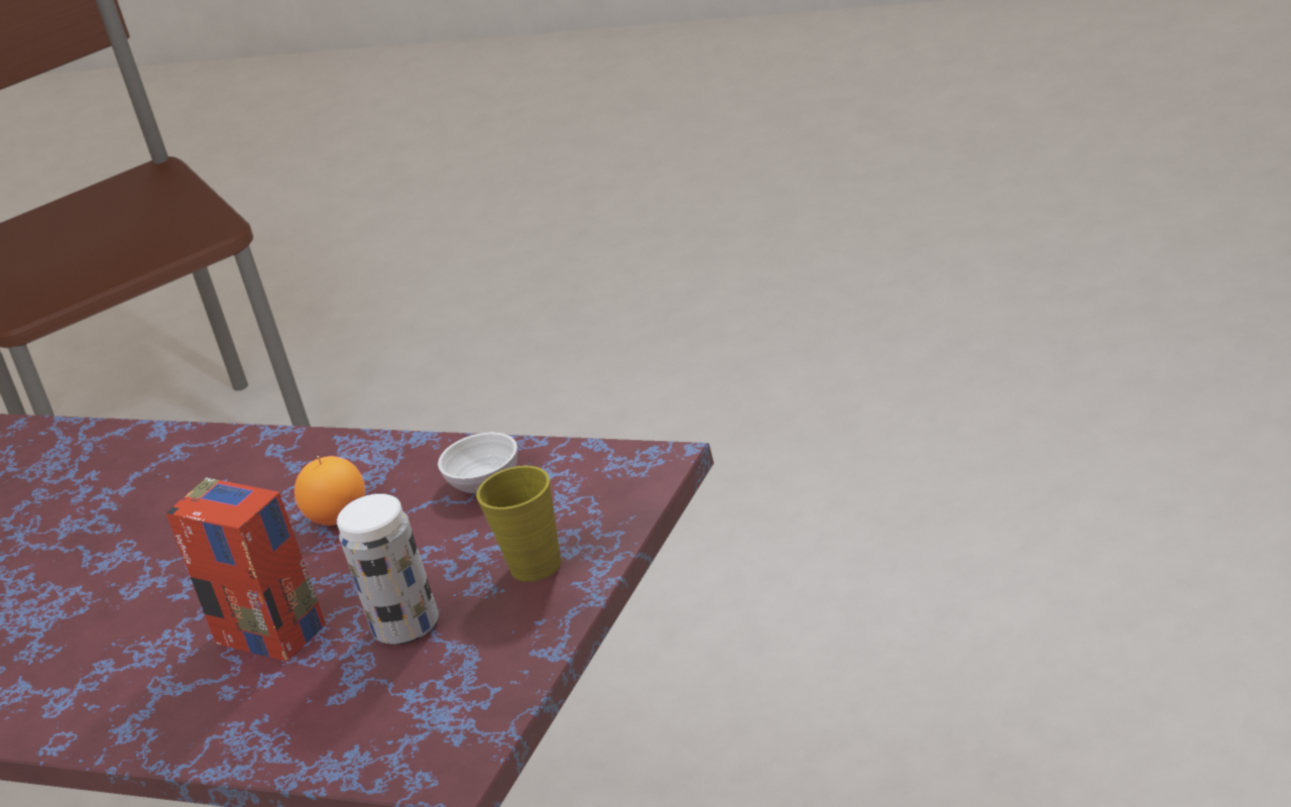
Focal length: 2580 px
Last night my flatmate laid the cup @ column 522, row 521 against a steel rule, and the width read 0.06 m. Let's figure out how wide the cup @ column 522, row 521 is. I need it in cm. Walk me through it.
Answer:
Actual size ≈ 6.0 cm (as stated)
Answer: 6.0 cm
